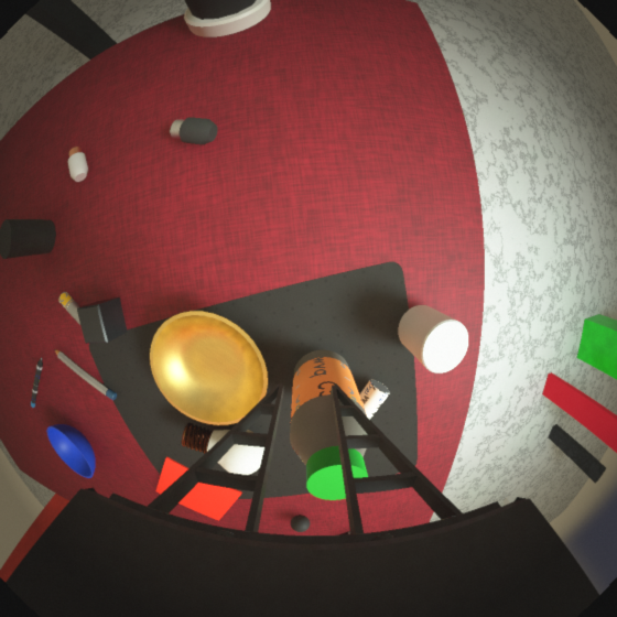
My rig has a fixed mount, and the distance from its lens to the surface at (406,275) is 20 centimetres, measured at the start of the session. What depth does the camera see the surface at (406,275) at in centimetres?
20
